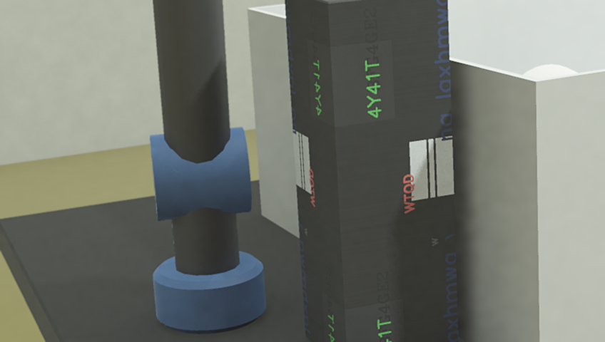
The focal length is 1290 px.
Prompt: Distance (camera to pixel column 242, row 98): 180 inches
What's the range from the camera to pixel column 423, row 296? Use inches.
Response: The depth is 29.5 inches.

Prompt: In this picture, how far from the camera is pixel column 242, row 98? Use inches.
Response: No need to estimate: it's 180 inches.

